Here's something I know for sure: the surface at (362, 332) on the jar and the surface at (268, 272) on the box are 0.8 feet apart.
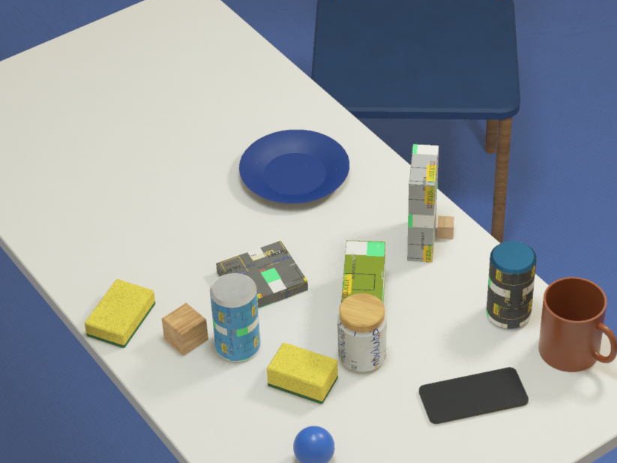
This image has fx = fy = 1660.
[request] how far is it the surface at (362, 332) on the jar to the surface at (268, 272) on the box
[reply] 0.8 feet.
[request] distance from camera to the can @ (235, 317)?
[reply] 7.9 feet.
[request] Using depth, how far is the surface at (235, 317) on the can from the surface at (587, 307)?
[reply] 1.7 feet.
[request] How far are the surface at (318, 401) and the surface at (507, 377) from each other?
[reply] 0.9 feet.
